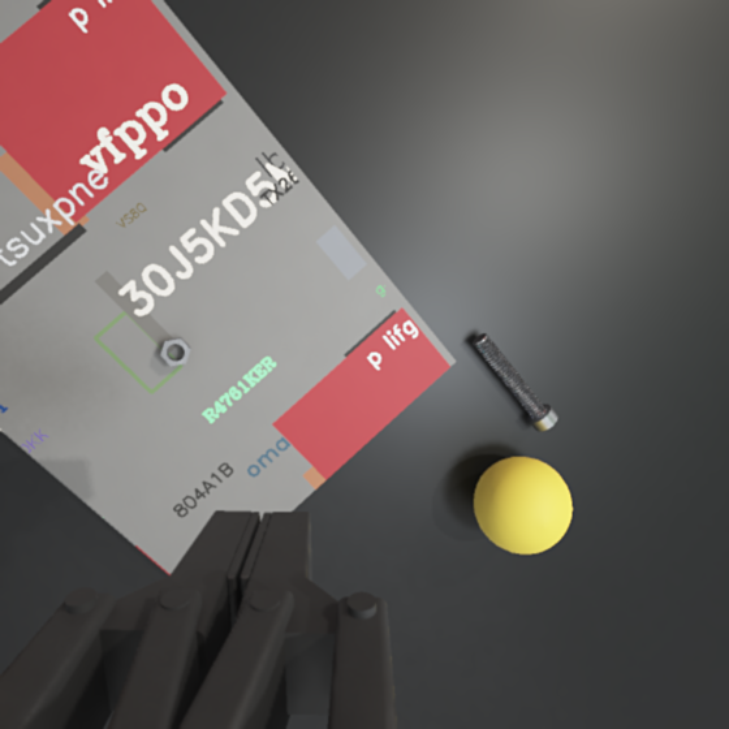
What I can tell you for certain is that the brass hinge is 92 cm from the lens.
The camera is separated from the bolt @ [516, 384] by 26.9 cm.
